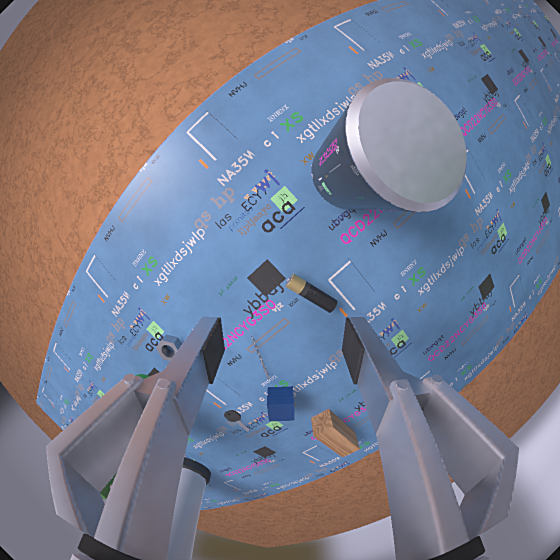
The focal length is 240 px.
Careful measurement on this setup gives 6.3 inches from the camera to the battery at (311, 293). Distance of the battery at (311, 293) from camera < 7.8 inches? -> yes
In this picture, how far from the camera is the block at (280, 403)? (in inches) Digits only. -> 6.9
